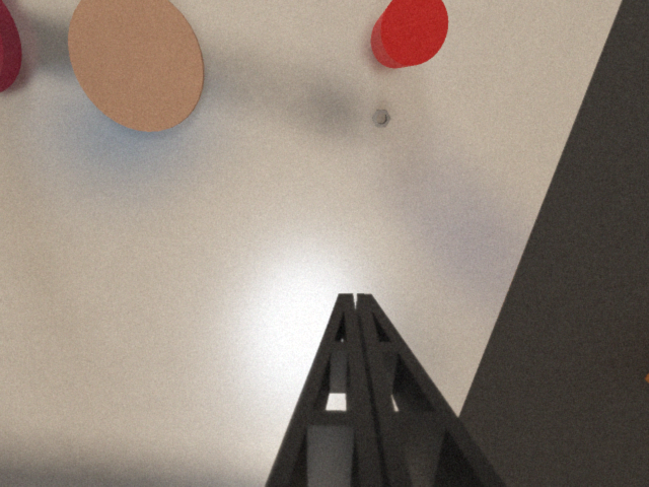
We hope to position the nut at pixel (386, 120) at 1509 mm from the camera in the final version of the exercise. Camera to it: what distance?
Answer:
284 mm.
